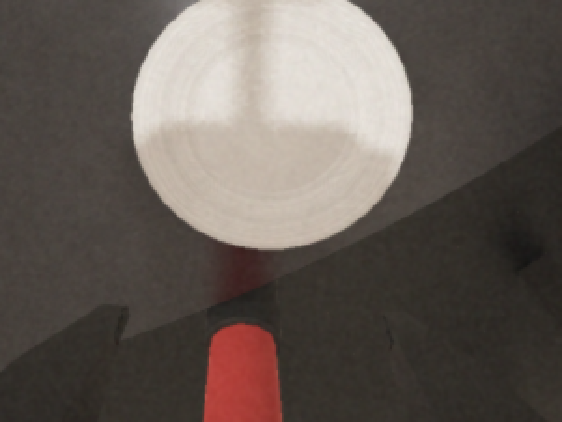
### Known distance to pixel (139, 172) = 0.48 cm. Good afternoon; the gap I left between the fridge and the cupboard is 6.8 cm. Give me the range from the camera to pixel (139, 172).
Roughly 40 cm. The 0.48 cm figure must have the wrong number or unit.

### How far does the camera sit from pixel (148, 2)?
32.7 cm

